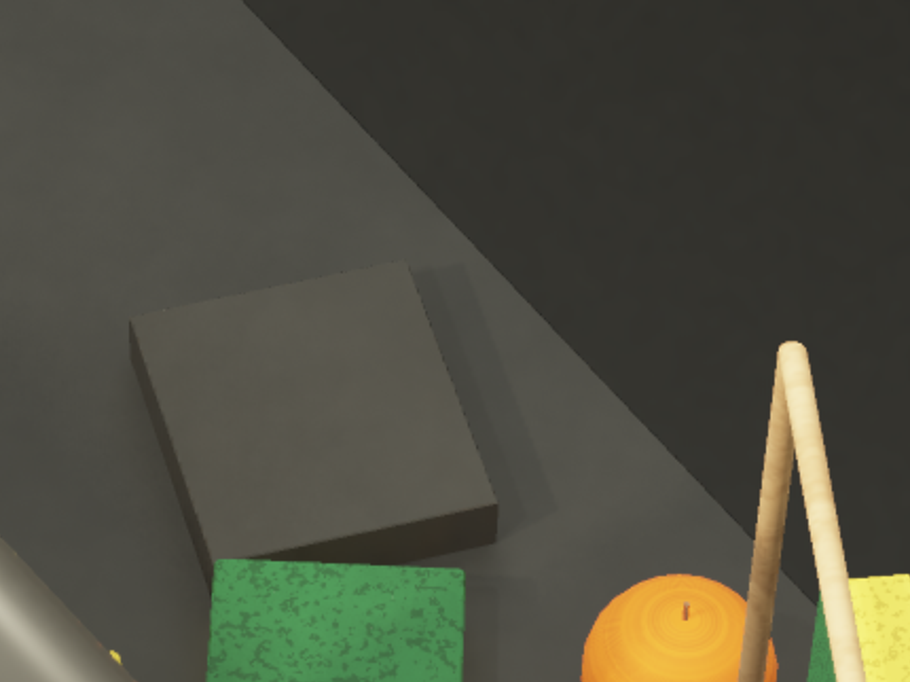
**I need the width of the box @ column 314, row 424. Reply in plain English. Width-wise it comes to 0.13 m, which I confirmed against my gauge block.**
That's given as 0.13 m.

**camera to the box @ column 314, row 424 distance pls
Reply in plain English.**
2.46 m from the camera.

